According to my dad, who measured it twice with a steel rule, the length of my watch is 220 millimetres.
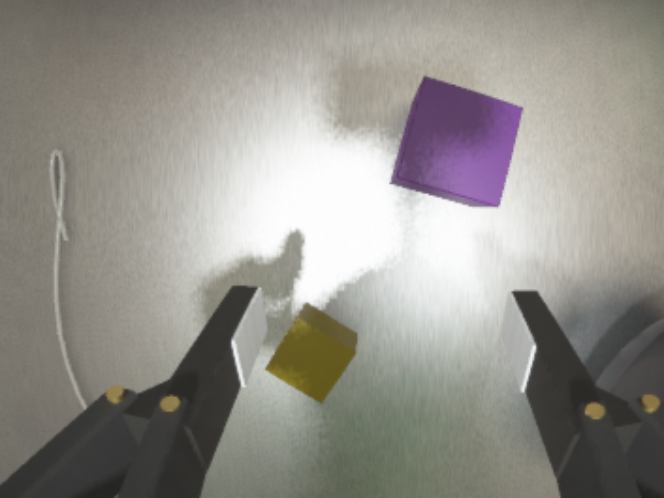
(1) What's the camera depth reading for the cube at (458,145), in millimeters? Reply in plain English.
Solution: The depth at the cube at (458,145) is 195 millimetres.
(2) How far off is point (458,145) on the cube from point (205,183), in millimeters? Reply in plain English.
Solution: Taking depth into account, point (458,145) on the cube and point (205,183) are 154 millimetres apart.
